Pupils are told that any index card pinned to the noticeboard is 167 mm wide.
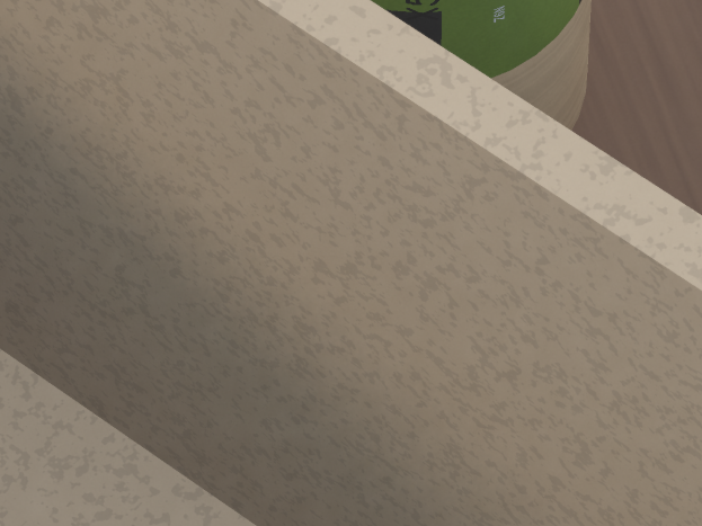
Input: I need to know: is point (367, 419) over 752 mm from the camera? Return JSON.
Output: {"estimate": true}
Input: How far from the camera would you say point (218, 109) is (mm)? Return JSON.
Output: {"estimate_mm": 871}
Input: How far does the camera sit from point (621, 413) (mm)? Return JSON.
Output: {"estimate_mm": 856}
